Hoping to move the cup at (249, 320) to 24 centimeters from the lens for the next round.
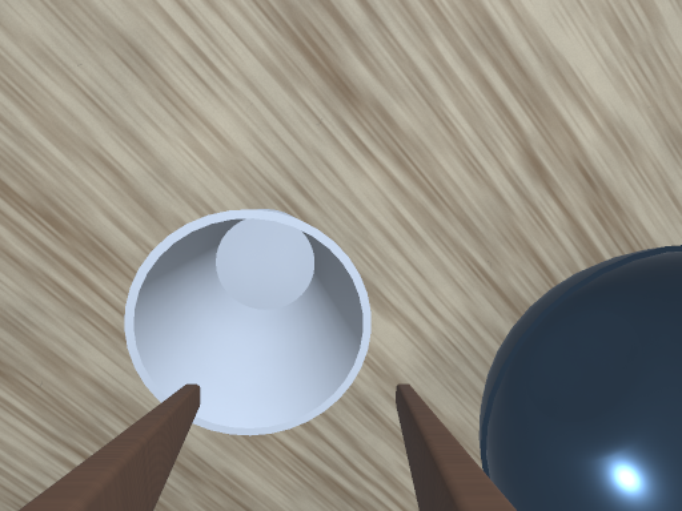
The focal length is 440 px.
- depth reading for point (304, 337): 21 centimeters
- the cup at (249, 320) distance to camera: 23 centimeters
